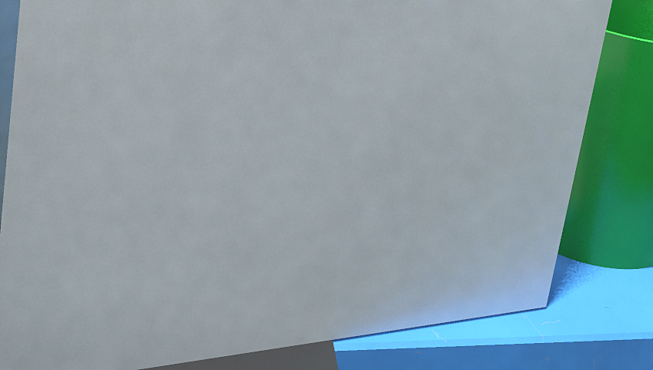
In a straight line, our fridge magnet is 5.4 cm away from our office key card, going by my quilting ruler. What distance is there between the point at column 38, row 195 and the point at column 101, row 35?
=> 5.5 cm
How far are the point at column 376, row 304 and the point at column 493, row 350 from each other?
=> 5.4 cm
